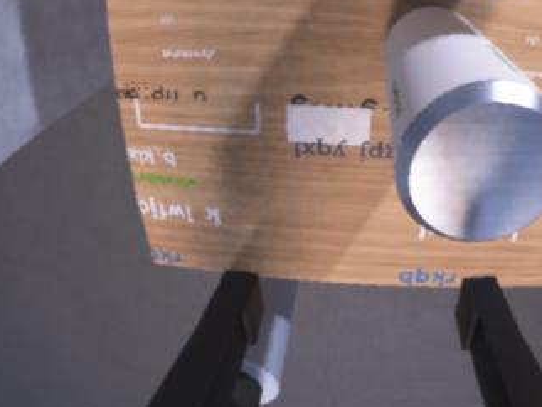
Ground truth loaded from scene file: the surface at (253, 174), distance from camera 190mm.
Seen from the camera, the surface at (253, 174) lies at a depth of 190mm.
